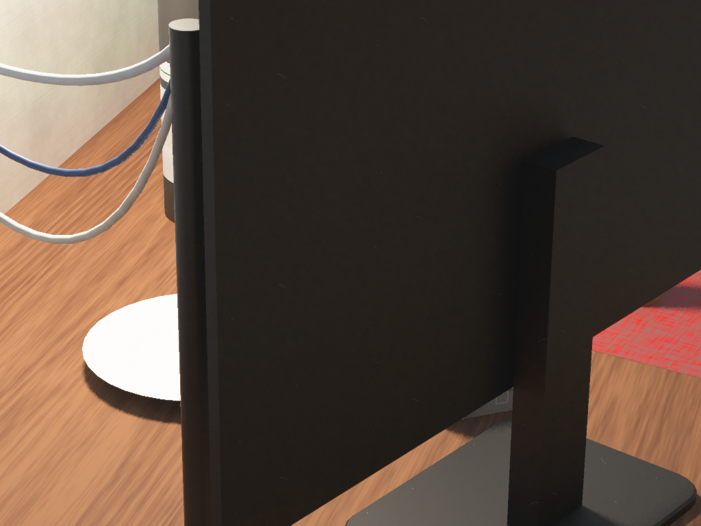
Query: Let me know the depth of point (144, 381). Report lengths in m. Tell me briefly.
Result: Roughly 1.61 metres from the viewpoint.
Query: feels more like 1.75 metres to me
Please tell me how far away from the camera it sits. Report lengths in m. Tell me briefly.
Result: It's roughly 1.61 metres from the lens.
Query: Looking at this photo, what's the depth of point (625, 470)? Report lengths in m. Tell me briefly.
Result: Point (625, 470) sits about 1.49 metres away.
